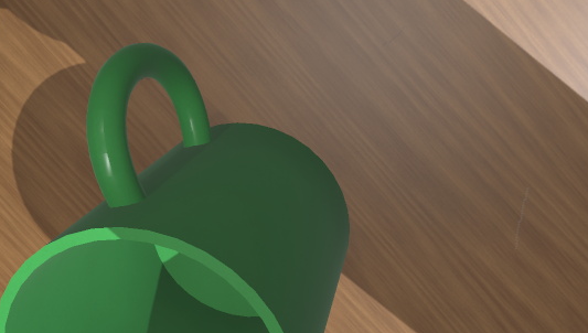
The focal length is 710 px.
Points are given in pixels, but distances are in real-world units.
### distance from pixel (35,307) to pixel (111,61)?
About 0.07 meters.

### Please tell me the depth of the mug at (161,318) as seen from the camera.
I'd estimate 0.256 meters.

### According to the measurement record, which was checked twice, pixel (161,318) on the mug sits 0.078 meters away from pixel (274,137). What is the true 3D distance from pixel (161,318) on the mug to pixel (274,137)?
0.078 meters

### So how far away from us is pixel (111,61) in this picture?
That's 0.185 meters.

